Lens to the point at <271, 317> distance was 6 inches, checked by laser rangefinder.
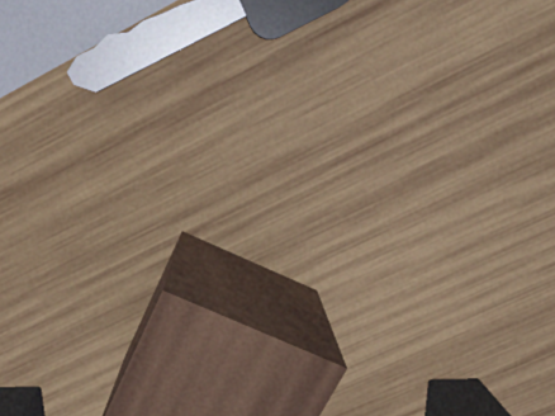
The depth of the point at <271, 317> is 6 inches.
